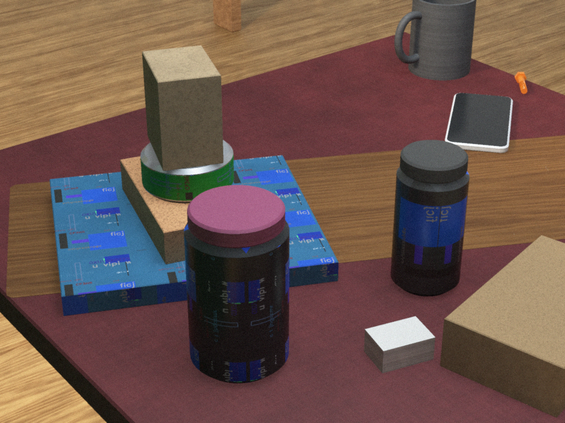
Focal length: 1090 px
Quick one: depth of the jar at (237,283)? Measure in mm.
788 mm.

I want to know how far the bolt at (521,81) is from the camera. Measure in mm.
1341 mm.

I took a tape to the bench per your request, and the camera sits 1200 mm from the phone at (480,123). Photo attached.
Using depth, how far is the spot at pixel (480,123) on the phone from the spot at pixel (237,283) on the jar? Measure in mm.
524 mm.

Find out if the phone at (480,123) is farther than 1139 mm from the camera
Yep.

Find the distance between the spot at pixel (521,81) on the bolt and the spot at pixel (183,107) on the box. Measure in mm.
545 mm.

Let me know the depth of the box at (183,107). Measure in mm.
903 mm.

